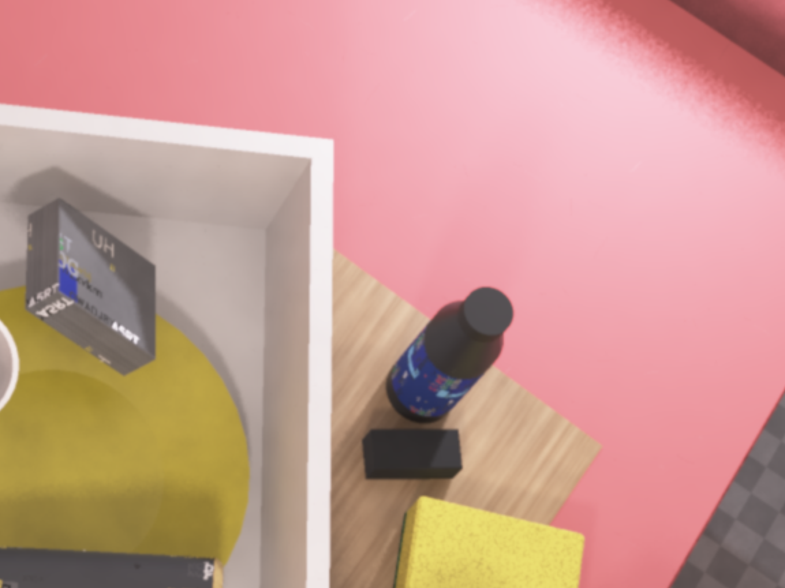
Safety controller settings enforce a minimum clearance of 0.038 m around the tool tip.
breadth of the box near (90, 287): 0.09 m.
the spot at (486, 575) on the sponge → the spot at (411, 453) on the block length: 0.09 m.
